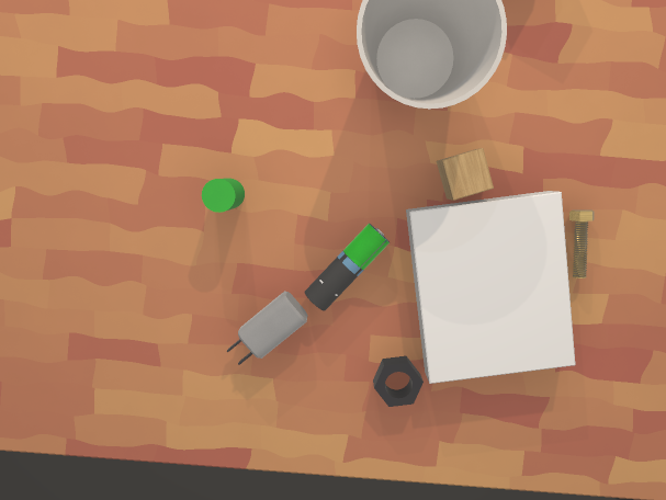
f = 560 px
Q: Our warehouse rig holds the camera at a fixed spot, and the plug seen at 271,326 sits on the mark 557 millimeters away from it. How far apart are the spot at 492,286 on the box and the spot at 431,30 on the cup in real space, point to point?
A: About 256 millimeters.
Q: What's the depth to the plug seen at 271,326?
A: 557 millimeters.
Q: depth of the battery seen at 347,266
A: About 552 millimeters.
